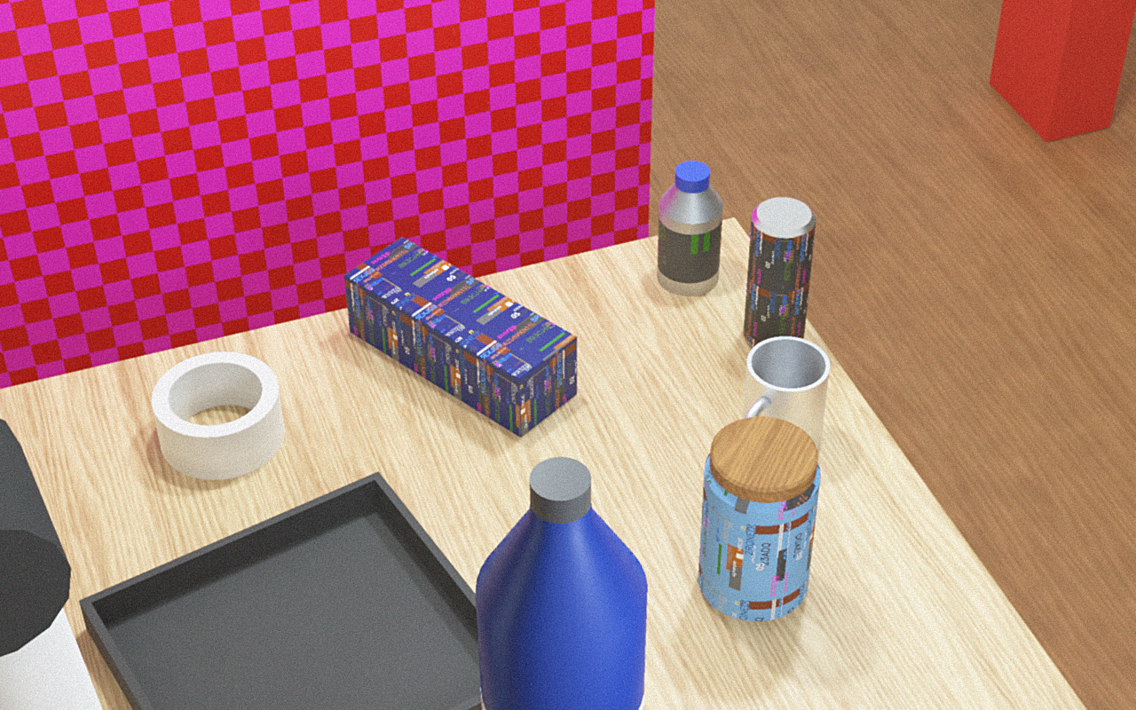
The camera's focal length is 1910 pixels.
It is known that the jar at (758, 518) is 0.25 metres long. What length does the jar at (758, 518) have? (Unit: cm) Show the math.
Actual size ≈ 25.0 cm (your figure)
There's nothing to calculate: the length is 25.0 cm.
